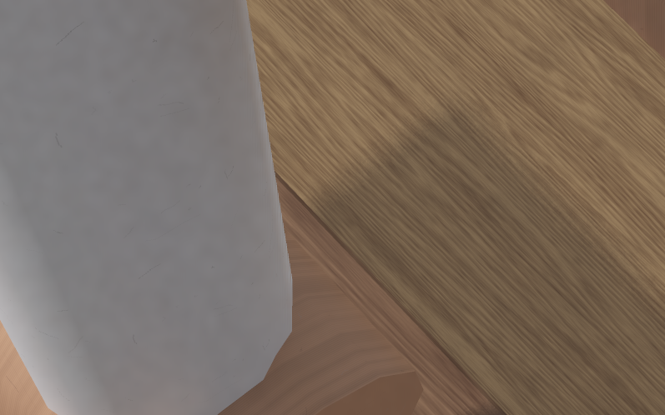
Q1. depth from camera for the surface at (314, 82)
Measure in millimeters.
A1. ~1777 millimeters

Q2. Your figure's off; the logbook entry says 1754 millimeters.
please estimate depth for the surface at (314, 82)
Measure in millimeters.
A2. 1754 millimeters

